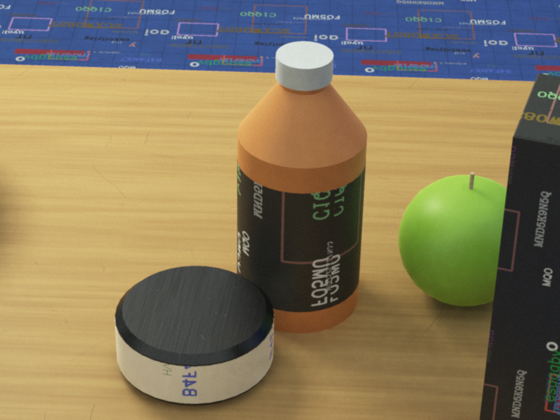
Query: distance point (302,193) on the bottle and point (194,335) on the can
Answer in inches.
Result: 3.7
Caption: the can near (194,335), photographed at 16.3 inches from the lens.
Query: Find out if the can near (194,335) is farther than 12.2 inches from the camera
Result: Yes.
